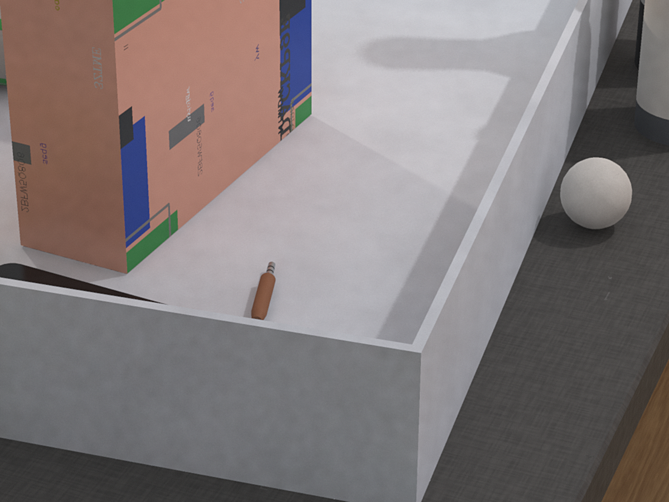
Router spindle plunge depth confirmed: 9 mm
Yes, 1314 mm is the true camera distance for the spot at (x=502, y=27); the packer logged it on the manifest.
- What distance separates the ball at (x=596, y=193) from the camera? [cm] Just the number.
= 105.7
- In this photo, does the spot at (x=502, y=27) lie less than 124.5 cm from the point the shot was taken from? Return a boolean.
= false
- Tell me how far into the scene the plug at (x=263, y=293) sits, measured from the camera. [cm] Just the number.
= 99.8
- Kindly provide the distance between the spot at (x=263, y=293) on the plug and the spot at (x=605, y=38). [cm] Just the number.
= 36.4
